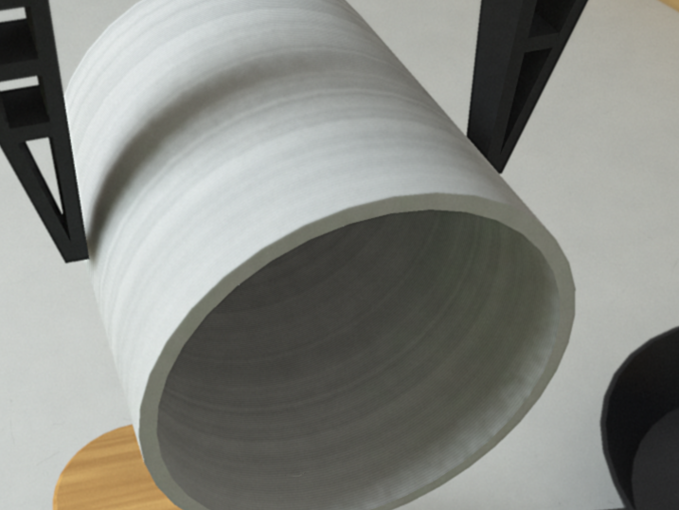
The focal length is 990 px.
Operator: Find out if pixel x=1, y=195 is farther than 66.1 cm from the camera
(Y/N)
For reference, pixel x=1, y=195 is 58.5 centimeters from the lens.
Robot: N
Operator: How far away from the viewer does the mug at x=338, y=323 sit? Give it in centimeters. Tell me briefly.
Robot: 17.8 cm.
